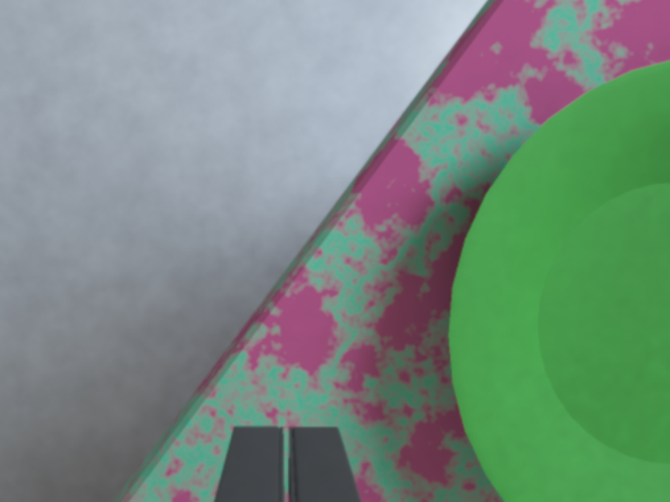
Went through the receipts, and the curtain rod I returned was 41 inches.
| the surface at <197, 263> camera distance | 32 inches |
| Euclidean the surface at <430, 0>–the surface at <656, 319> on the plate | 31 inches |
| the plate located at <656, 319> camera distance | 7 inches |
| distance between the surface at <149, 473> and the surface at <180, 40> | 30 inches |
